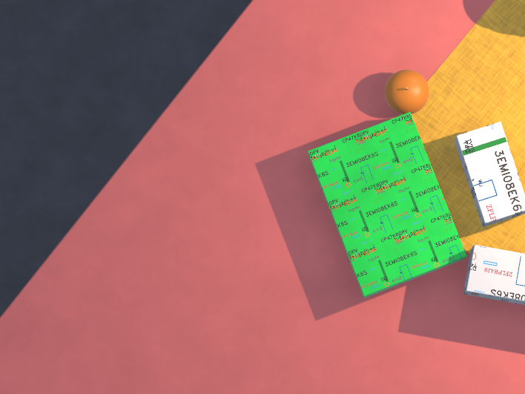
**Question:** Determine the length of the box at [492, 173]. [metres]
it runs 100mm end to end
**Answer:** 0.1 metres

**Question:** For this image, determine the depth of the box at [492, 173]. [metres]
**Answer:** around 2.23 metres

